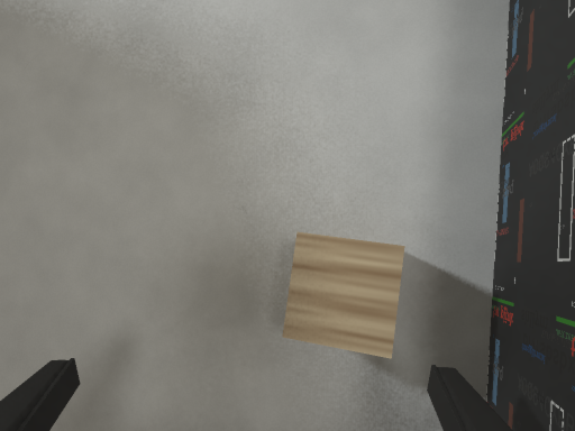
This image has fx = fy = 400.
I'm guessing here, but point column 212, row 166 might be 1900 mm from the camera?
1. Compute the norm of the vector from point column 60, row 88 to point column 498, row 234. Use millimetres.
239
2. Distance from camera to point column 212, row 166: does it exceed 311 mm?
nope
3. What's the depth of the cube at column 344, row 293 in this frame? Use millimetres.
143
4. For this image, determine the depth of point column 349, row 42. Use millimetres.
194
